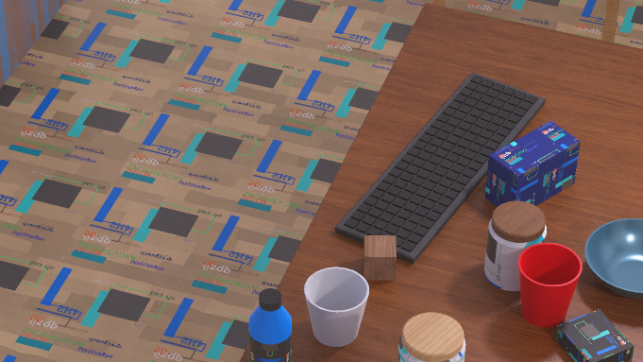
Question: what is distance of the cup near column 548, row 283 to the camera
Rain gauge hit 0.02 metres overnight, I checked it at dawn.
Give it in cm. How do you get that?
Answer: Actual size: about 11.6 cm
Edges: (550, 243), (550, 326)
Size in pixels = 326 - 243 = 83 px
Focal length: about 1950 px
Depth = focal length * actual size / size in pixels = 1950 * 11.6 / 83 = 272.5 cm
